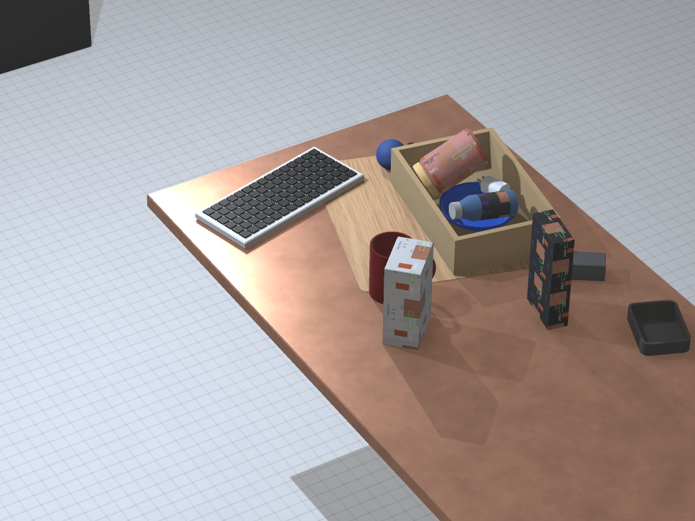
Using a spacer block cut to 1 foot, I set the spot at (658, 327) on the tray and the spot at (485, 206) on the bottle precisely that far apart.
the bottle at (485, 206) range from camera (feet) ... 11.2
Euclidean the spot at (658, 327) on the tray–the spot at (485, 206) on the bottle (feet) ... 1
